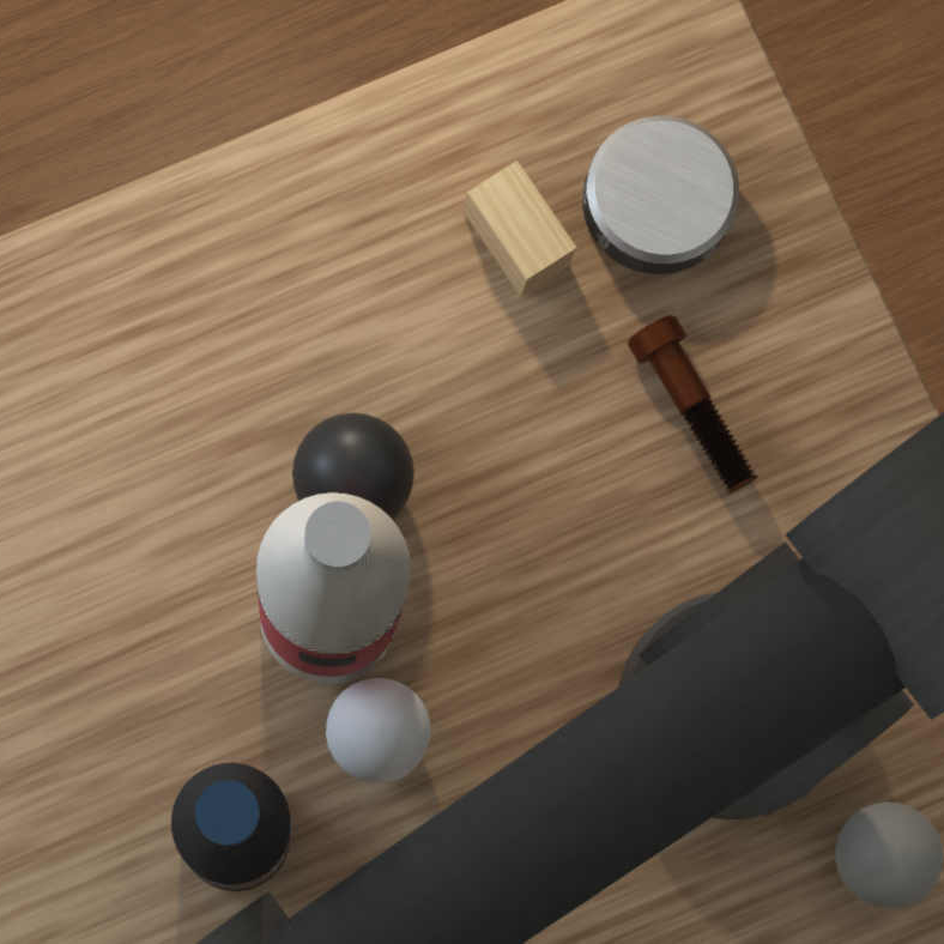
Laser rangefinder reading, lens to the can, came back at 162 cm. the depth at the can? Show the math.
Depth = 162.0 cm, as given
No estimate is needed, so the answer is 162.0 cm.
